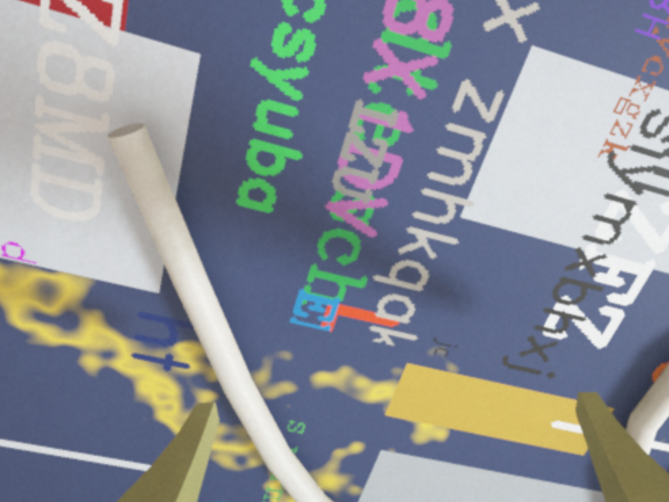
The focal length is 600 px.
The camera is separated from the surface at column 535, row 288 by 13.5 centimeters.
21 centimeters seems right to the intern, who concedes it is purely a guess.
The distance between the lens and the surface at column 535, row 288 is 13.5 centimeters.
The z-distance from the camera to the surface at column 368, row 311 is 14 centimeters.
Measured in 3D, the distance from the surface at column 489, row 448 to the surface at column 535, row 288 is 5.3 centimeters.
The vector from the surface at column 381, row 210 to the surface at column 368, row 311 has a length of 2.6 centimeters.
